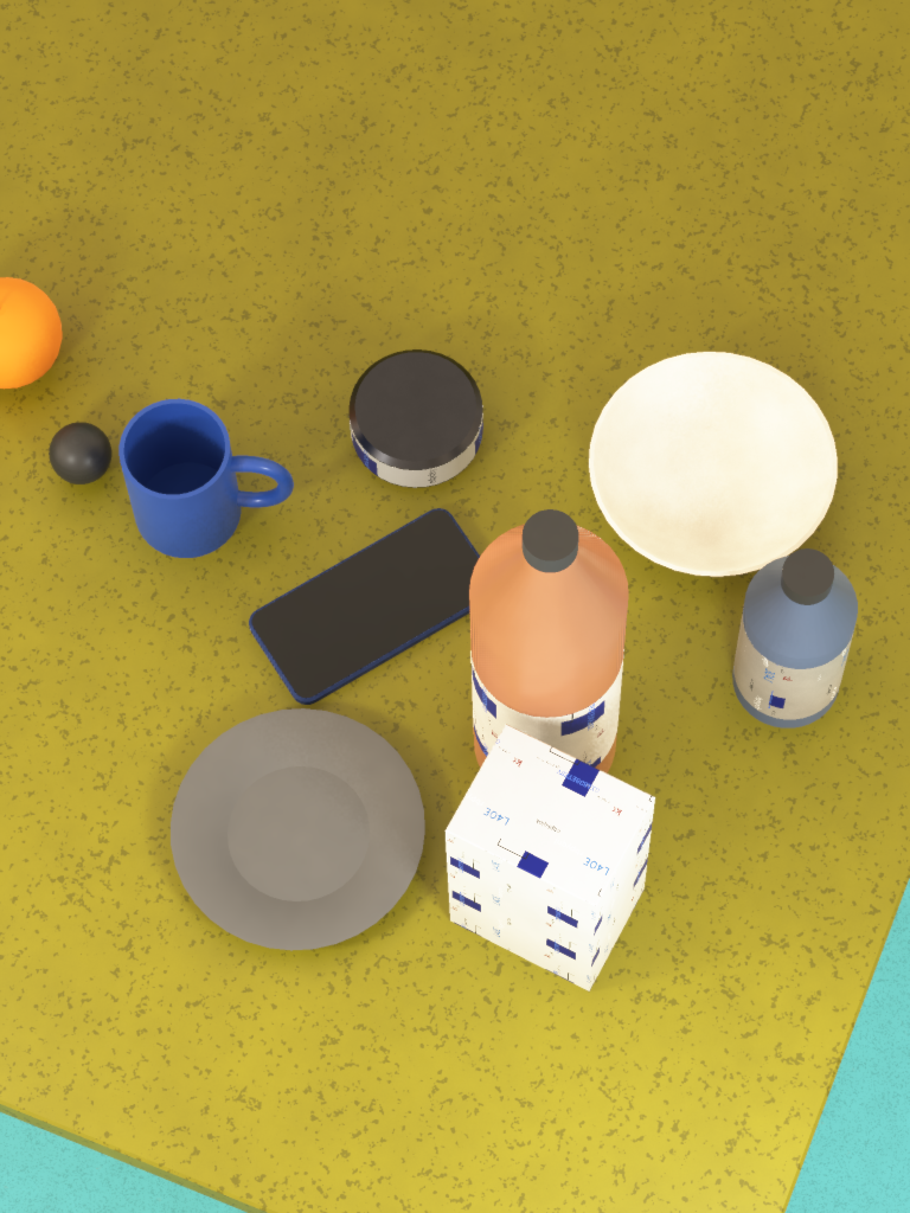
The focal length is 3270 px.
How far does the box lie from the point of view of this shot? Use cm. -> around 181 cm
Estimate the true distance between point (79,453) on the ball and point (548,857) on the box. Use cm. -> around 45 cm
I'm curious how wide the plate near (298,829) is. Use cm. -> around 15 cm
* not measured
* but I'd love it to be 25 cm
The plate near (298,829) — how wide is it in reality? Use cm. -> around 15 cm
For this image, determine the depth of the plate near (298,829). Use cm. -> around 199 cm
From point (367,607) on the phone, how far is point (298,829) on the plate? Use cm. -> around 15 cm
